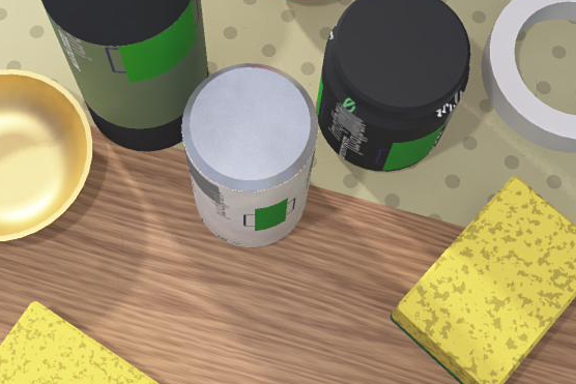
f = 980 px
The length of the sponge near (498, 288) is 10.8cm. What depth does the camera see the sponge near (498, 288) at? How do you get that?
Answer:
Real size = 10.8 cm (from the question)
Edge pixels: (436, 360), (560, 212)
Size in pixels = √((560 - 436)² + (360 - 212)²) = 193 px
Distance from the camera = focal length × real size / size in pixels = 980 × 10.8 / 193 = 54.8 cm
